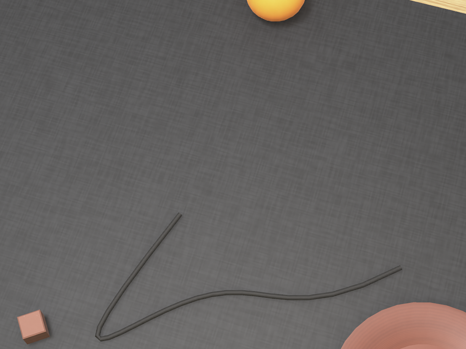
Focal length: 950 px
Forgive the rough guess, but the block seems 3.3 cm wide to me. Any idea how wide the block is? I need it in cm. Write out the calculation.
Distance ≈ 109.3 cm
Edge pixels: (20, 331), (45, 322)
Span in pixels = √((45 − 20)² + (331 − 322)²) = 27 px
Physical span = distance × span in pixels ÷ focal length = 109.3 × 27 ÷ 950 = 3.1 cm
